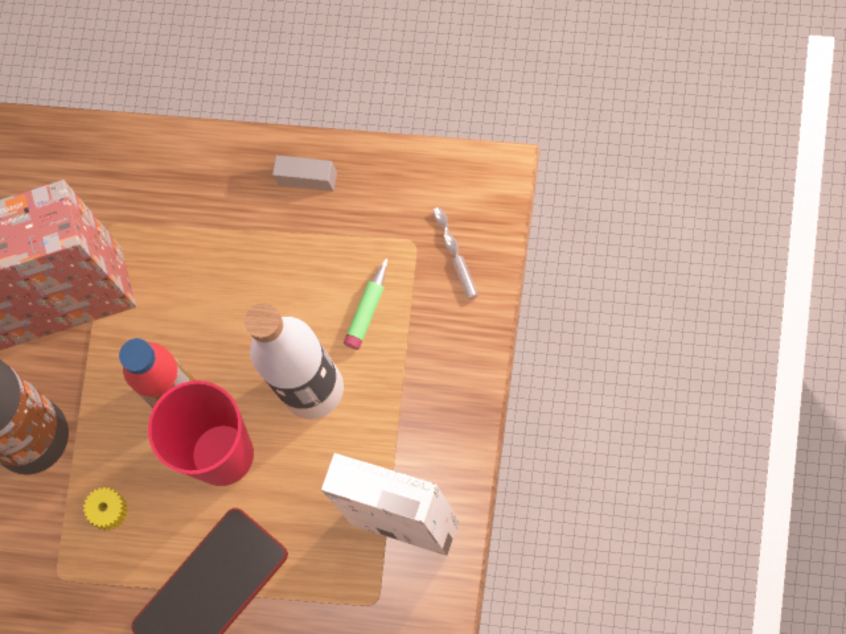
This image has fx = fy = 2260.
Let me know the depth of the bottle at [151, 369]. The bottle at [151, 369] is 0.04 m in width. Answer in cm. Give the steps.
Physical size = 4.0 cm (as stated)
Edge pixels: (132, 388), (168, 353)
Size in the image = sqrt((168 - 132)**2 + (388 - 353)**2) = 50 px
Depth = focal length * physical size / size in the image = 2260 * 4.0 / 50 = 180.8 cm
